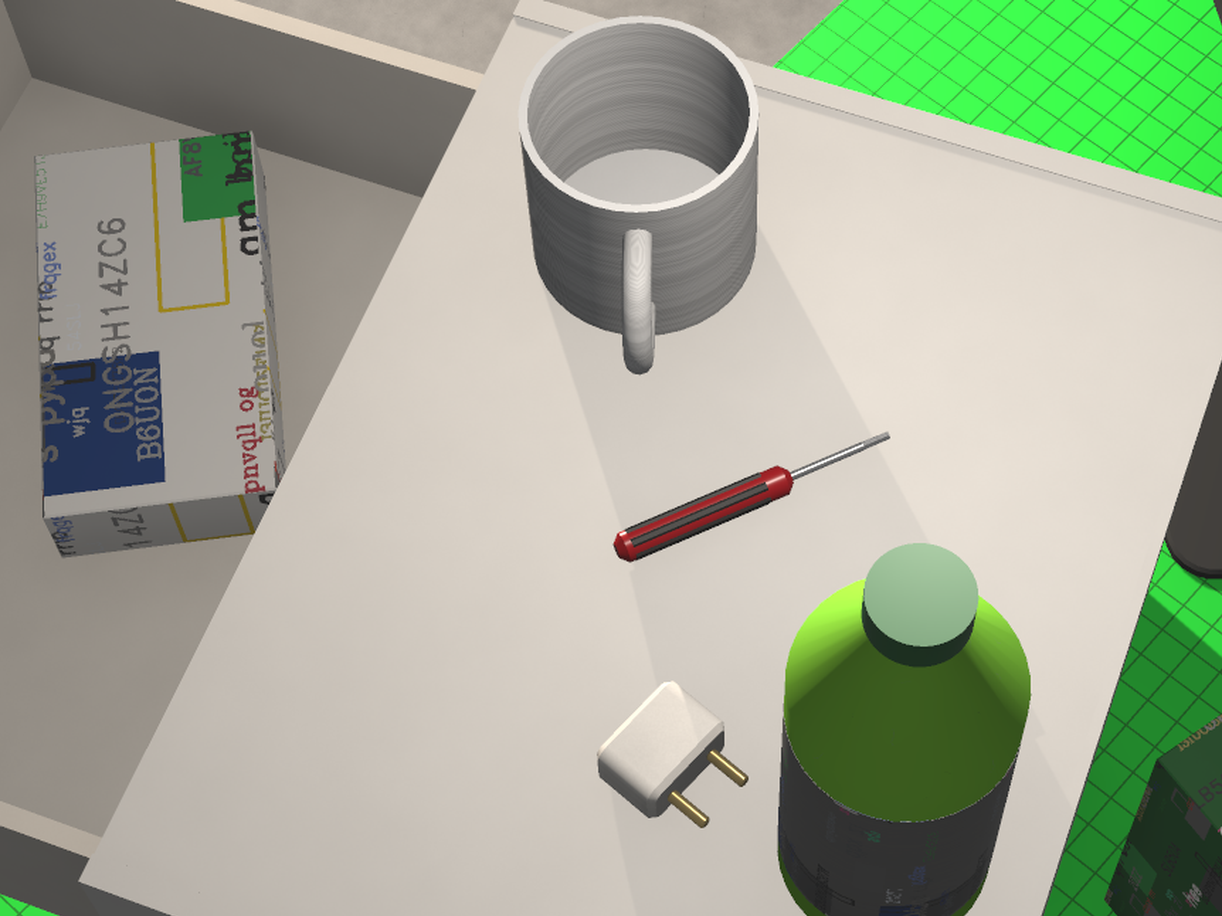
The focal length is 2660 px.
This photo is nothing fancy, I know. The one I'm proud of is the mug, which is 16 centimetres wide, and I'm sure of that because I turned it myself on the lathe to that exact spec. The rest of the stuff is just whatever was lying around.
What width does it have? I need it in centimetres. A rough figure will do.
16 centimetres
